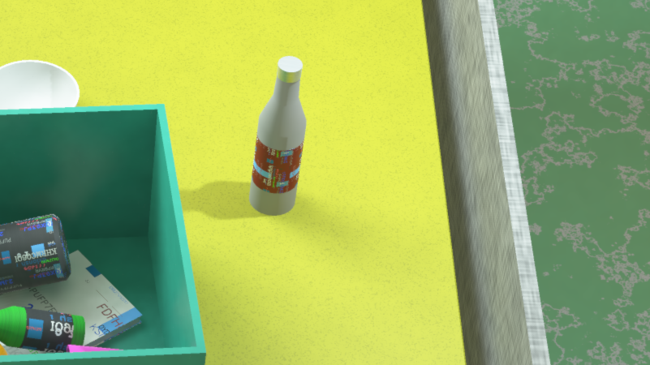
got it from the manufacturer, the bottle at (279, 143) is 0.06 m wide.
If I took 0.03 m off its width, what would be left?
0.03 m
